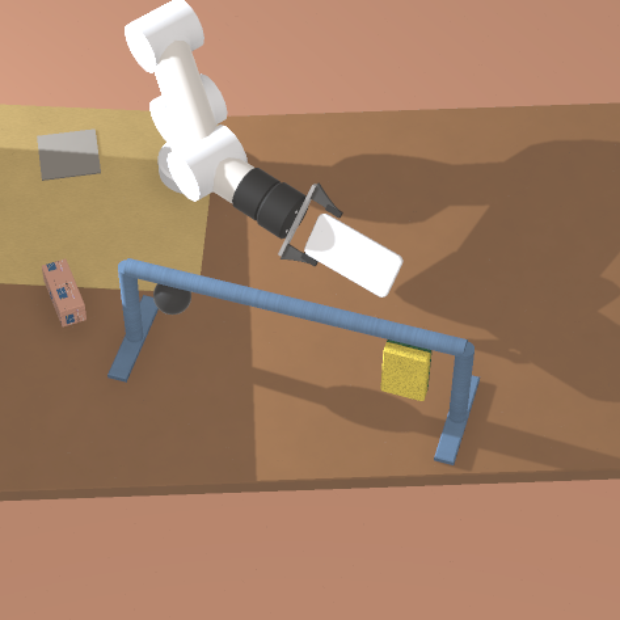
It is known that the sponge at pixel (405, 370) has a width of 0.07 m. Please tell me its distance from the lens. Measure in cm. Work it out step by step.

Actual span = 7.0 cm (from the question)
Edges: (383, 365), (429, 376)
Apparent span = √((429 − 383)² + (376 − 365)²) = 47 px
Focal length ≈ 1940 px
Depth = focal length × actual span / apparent span = 1940 × 7.0 / 47 = 288.9 cm
